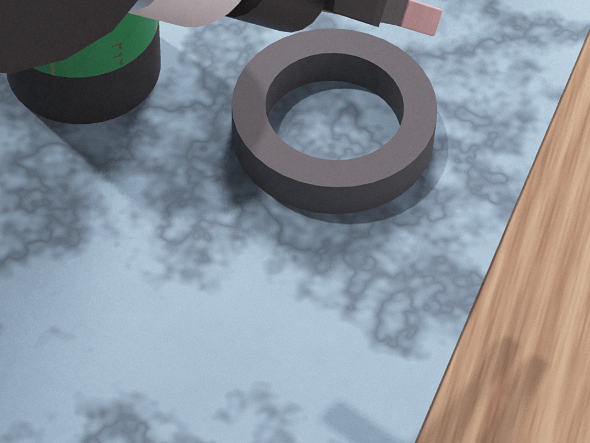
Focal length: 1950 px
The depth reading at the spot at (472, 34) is 113 cm.
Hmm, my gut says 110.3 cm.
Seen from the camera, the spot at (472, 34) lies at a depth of 113 cm.
